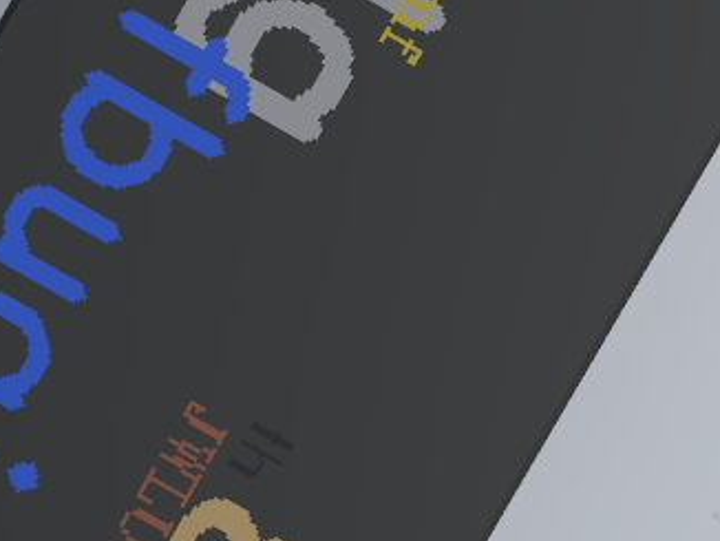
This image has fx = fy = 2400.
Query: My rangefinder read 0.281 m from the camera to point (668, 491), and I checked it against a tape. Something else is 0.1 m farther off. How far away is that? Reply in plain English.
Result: It works out to 0.381 m.
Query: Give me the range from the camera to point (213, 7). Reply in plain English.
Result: Measured from the camera, point (213, 7) is 0.241 m away.
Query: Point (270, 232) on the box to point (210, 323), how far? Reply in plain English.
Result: The direct distance between point (270, 232) on the box and point (210, 323) works out to 0.011 m.
